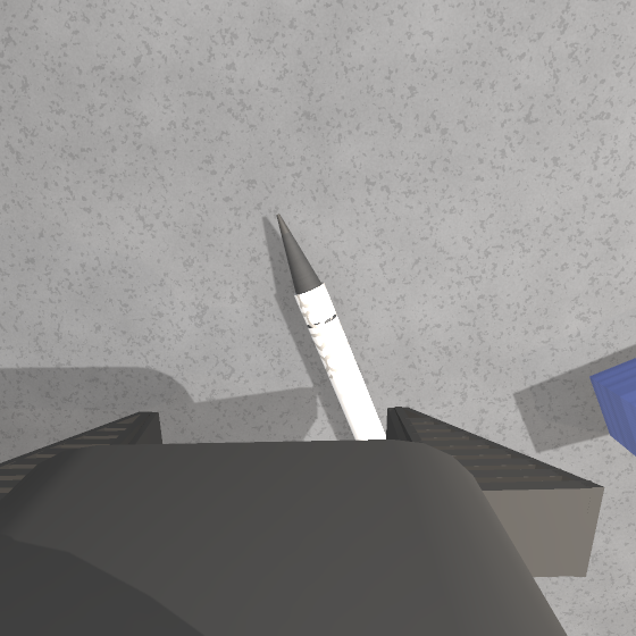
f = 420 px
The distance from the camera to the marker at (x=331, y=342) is 15.3 centimetres.
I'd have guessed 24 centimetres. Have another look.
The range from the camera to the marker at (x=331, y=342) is 15.3 centimetres.
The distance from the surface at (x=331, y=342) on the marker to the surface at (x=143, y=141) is 9.8 centimetres.
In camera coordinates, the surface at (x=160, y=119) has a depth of 14.7 centimetres.
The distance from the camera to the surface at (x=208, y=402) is 17.4 centimetres.
